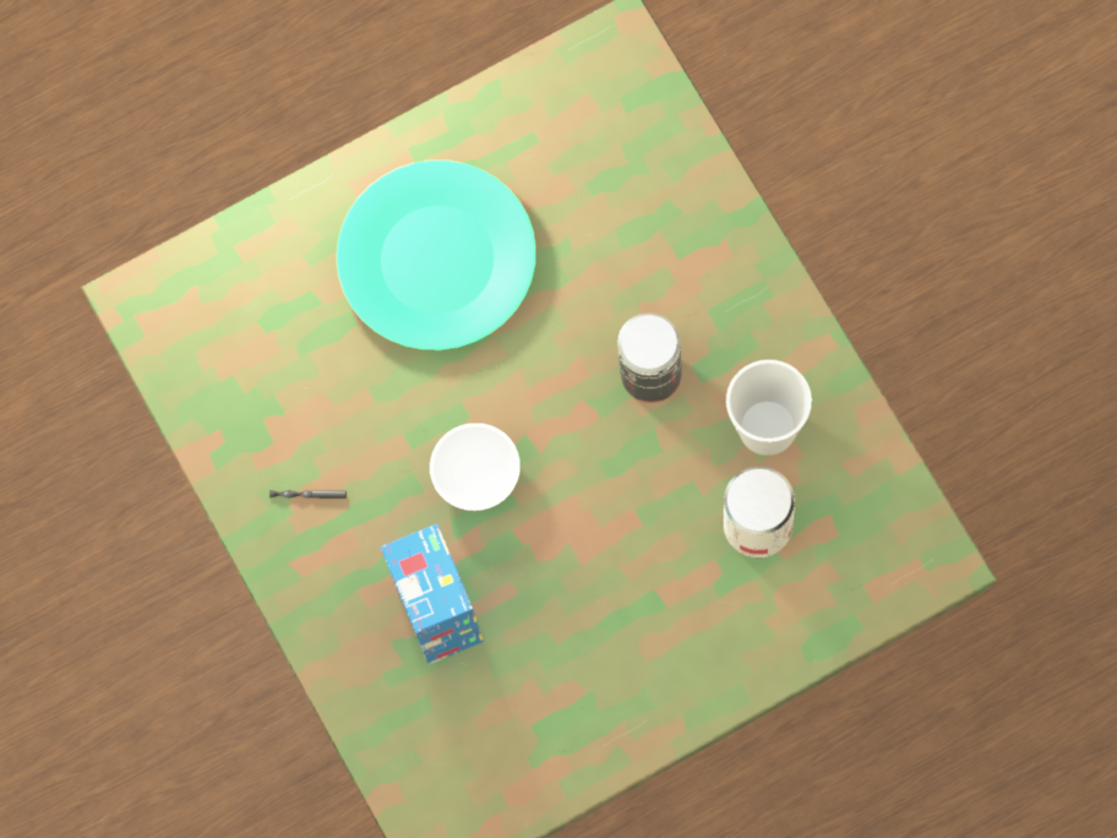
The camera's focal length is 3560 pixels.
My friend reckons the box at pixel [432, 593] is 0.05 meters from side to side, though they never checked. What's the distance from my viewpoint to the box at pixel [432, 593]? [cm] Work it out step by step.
Physical size ≈ 6.1 cm
Edges: (405, 605), (460, 582)
Size in the image = √((460 − 405)² + (605 − 582)²) = 60 px
Depth = focal length × physical size / size in the image = 3560 × 6.1 / 60 = 361.9 cm
